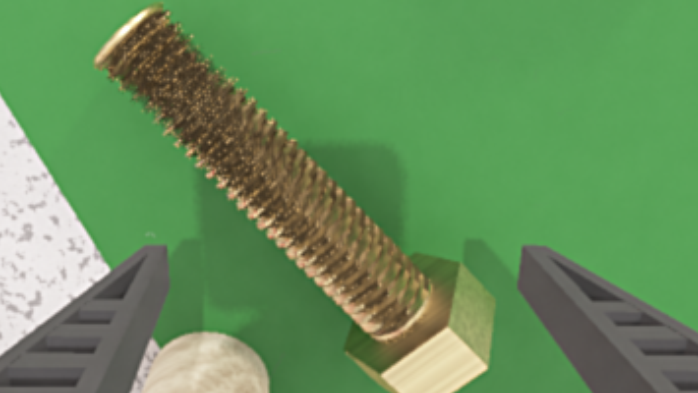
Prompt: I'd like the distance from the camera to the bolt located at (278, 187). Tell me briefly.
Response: Roughly 11cm from the viewpoint.

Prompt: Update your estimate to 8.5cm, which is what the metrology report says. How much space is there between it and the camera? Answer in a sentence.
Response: The camera is 8.5cm from the bolt located at (278, 187).

